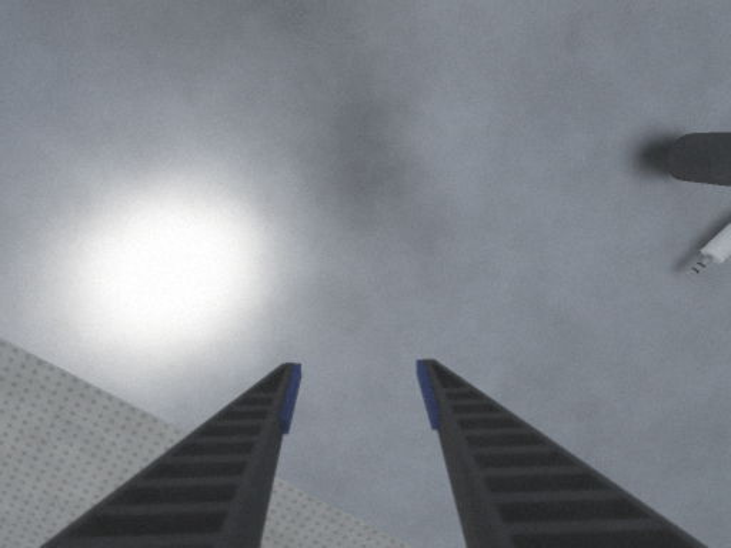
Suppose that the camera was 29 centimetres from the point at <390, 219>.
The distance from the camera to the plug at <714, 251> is 28.5 centimetres.
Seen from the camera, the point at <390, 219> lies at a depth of 29 centimetres.
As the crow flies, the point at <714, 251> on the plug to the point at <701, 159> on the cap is 7.3 centimetres.
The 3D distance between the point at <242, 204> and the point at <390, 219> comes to 10.1 centimetres.
